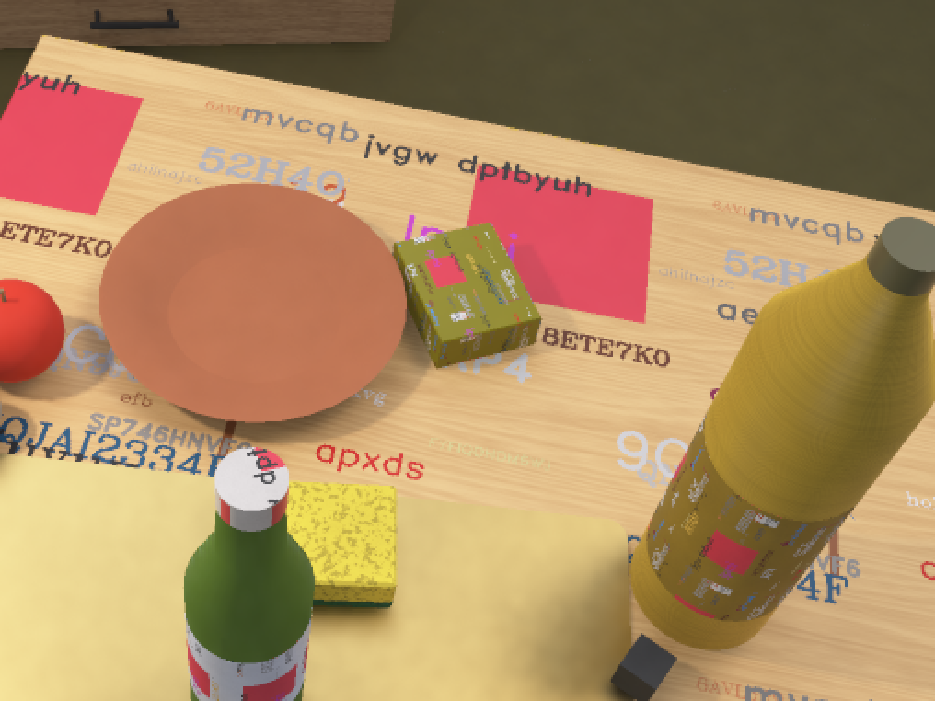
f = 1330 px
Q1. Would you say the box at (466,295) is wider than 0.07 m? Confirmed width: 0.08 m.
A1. Yes

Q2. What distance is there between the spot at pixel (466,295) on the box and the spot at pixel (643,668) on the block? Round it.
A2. 0.29 m

